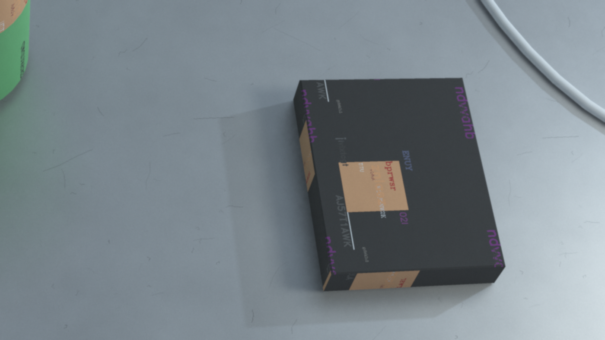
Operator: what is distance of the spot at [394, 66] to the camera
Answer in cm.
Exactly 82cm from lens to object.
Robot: 82cm.
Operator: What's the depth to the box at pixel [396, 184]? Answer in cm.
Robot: 75.4cm.
